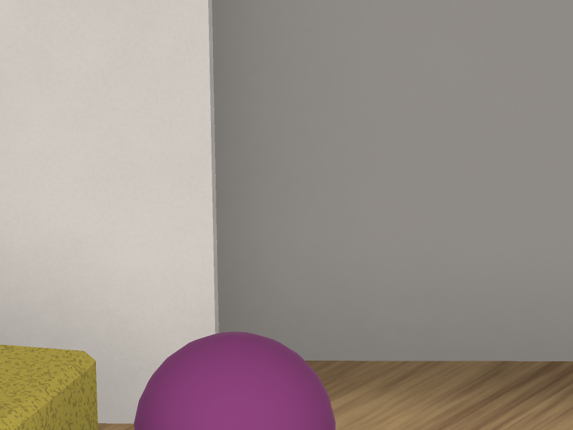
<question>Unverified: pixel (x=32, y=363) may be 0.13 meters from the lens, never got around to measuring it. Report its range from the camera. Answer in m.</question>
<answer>0.45 meters.</answer>
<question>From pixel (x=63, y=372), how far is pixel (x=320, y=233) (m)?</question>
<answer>0.09 meters.</answer>
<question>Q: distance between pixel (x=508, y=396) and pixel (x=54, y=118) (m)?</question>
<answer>0.13 meters.</answer>
